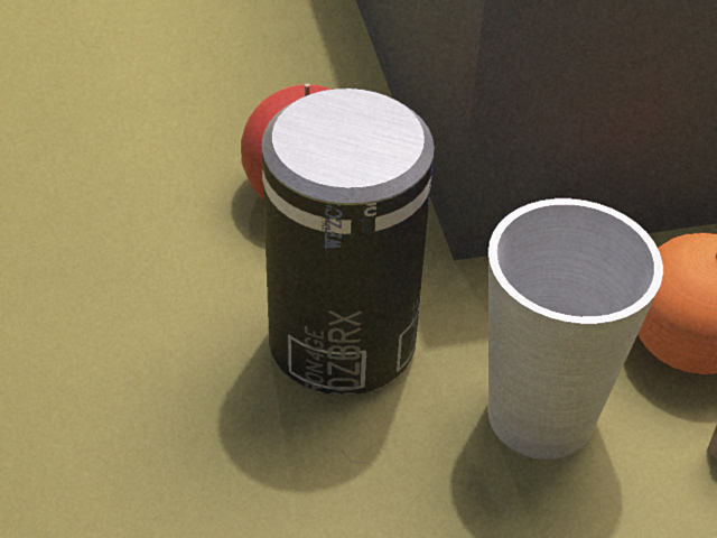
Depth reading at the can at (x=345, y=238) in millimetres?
approximately 470 mm
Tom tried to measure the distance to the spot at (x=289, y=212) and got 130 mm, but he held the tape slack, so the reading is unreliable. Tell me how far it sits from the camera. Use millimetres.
approximately 471 mm
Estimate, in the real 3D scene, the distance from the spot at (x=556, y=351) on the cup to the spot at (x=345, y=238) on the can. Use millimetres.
approximately 89 mm
